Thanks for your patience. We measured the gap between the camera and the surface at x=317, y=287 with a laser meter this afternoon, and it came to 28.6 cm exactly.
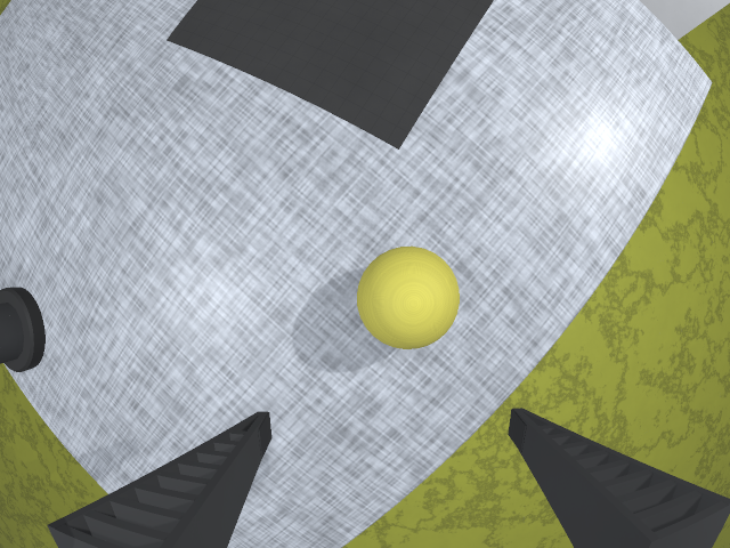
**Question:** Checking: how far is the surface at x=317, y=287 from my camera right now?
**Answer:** 28.6 cm

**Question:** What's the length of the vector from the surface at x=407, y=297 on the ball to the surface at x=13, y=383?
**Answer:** Approximately 170 cm

